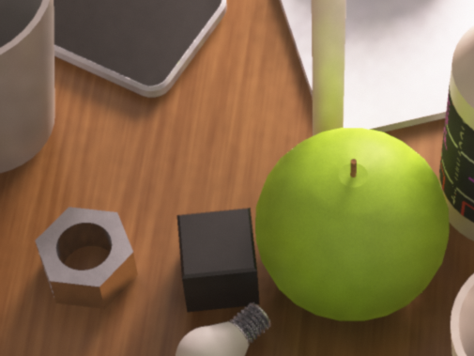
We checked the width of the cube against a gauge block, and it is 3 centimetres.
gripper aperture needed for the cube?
3 centimetres
